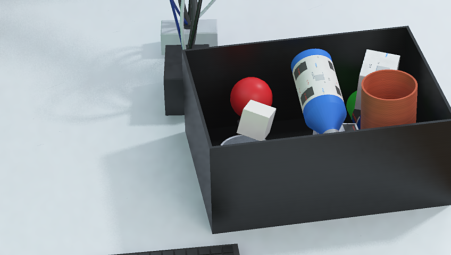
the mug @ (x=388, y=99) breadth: 0.3 ft
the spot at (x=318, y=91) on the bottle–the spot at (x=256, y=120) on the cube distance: 0.4 ft
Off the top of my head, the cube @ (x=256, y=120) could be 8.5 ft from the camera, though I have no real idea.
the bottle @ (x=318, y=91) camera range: 8.5 ft
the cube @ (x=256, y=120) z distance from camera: 8.4 ft
